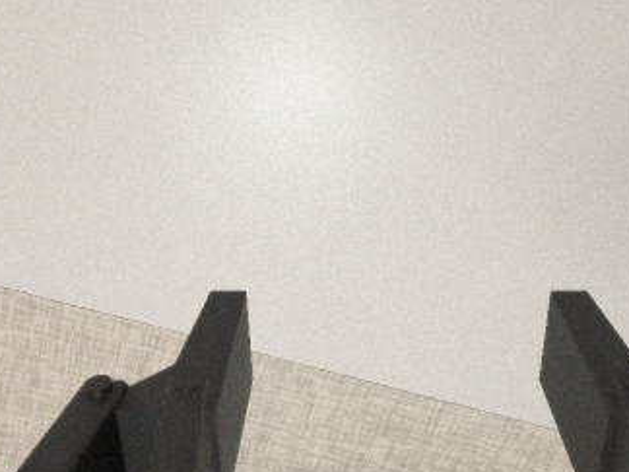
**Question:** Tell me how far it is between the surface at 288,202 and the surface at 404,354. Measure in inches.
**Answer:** 3.4in.

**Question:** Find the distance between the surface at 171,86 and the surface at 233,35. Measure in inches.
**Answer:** 1.2in.

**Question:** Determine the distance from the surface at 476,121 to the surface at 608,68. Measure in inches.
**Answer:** 2in.

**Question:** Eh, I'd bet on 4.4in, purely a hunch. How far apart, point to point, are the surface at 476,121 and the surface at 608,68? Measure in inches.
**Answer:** 2in.

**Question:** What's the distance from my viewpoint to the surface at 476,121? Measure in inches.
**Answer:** 11.2in.

